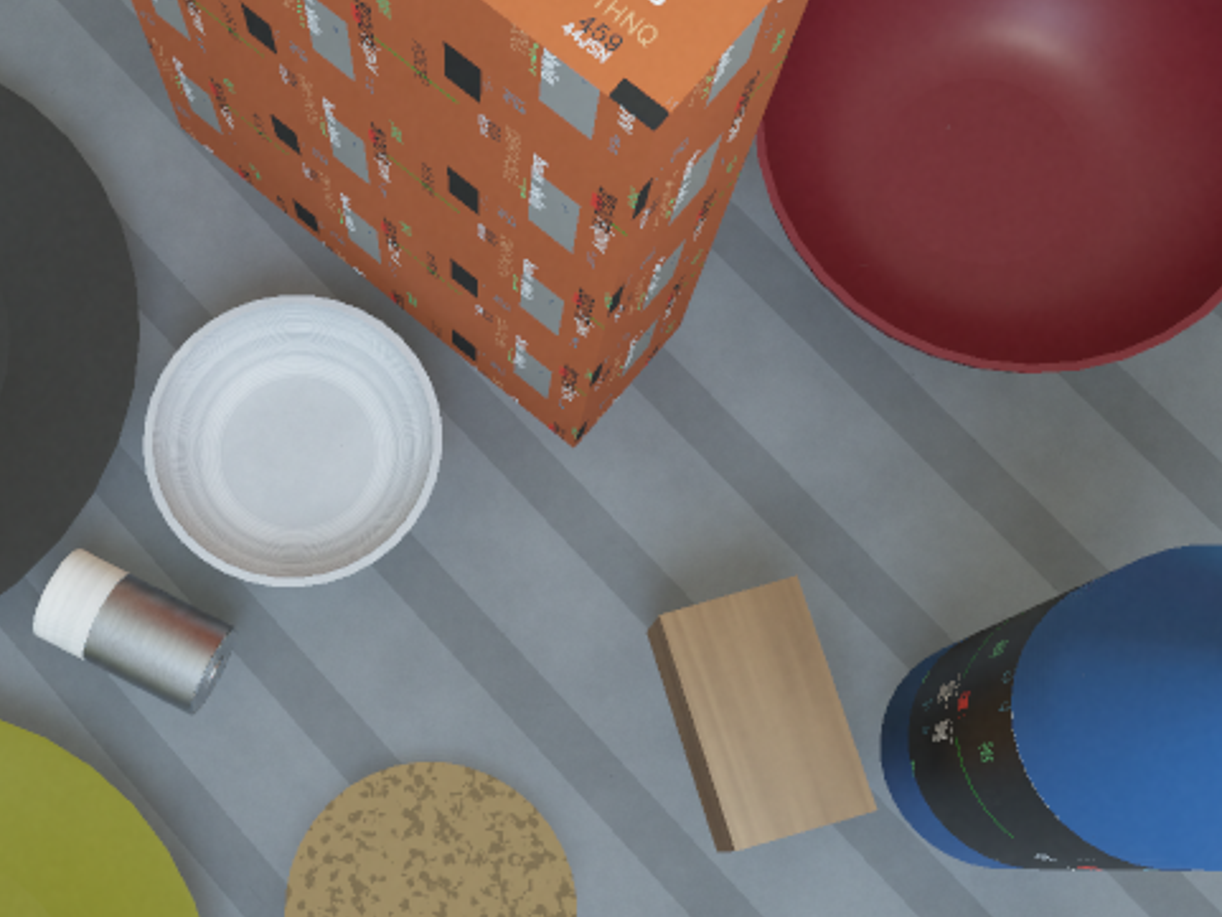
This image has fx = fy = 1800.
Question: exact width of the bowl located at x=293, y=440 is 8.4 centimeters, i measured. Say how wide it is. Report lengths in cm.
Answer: 8.4 centimeters

